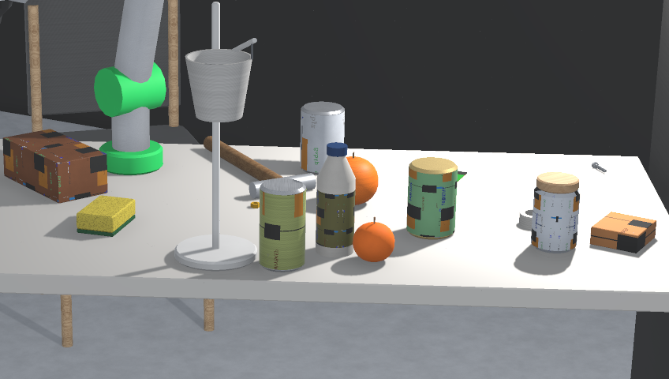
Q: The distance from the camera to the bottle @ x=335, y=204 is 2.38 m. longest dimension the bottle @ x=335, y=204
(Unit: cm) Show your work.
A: Distance from the camera = 238.0 cm (given)
Edges: (334, 257), (337, 142)
Span in pixels = sqrt((337 - 334)**2 + (257 - 142)**2) = 115 px
Focal length ~ 1640 px
Physical span = distance from the camera * span in pixels / focal length = 238.0 * 115 / 1640 = 16.7 cm
